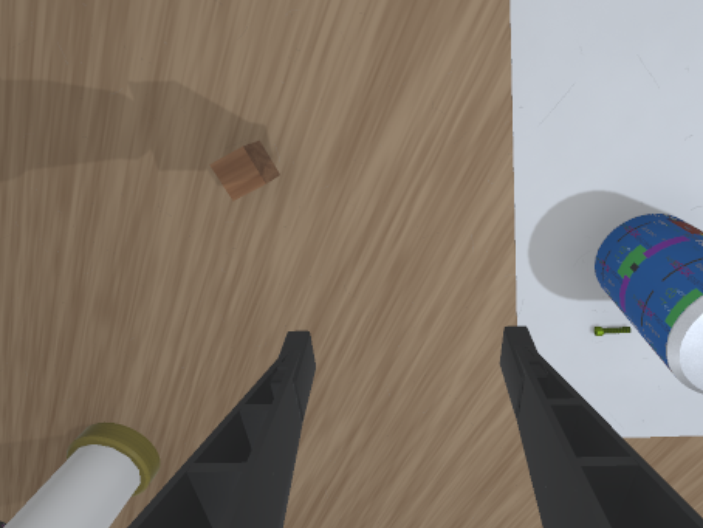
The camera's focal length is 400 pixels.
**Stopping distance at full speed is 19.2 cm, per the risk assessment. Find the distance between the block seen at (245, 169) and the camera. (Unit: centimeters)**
28.1 cm

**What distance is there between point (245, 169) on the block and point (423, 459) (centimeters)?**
32.5 cm

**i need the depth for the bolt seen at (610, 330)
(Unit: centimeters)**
30.5 cm

